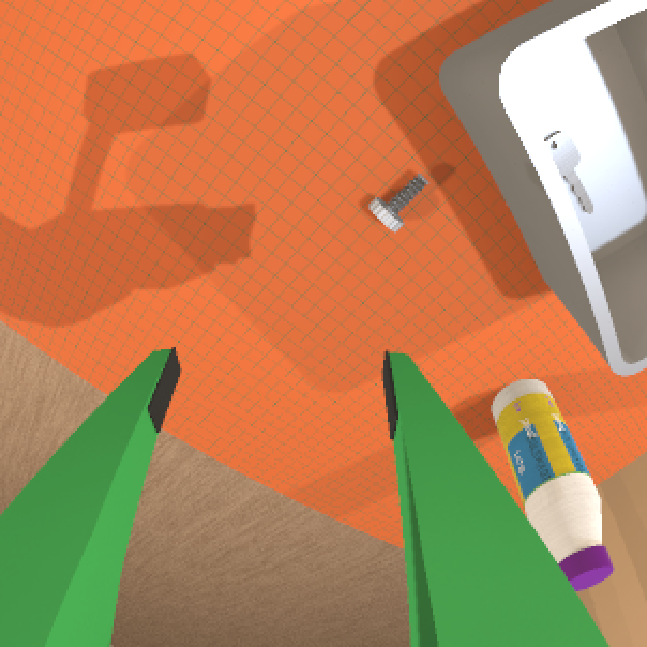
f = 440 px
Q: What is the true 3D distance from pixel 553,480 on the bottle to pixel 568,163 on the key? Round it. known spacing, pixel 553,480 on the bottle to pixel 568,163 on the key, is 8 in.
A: 8 in
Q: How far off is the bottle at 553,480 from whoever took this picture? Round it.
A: 10 in
